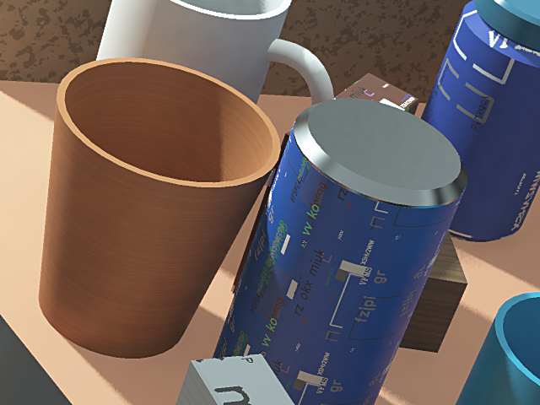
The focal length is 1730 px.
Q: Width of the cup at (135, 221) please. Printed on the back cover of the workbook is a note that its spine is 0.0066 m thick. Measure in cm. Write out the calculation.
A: Distance ≈ 65.4 cm
Opposite edges: (50, 159), (225, 254)
Span in the image = √((225 - 50)² + (254 - 159)²) = 199 px
Real span = distance × span in the image / focal length = 65.4 × 199 / 1730 = 7.5 cm
